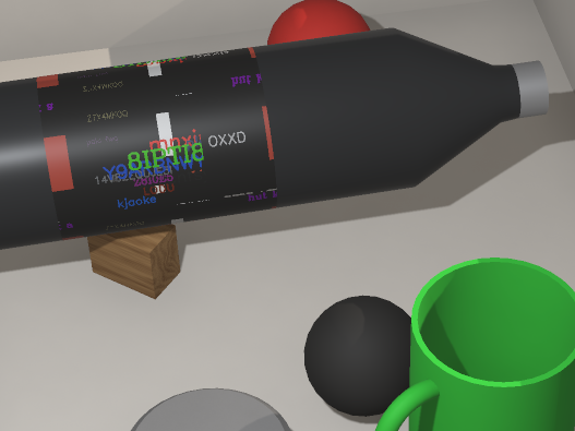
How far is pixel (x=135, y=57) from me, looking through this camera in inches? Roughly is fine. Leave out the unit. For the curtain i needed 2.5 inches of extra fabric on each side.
45
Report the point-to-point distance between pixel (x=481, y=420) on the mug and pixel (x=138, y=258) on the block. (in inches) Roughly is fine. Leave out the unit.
9
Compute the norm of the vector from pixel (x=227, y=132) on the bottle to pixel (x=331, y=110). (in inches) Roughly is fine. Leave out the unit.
2
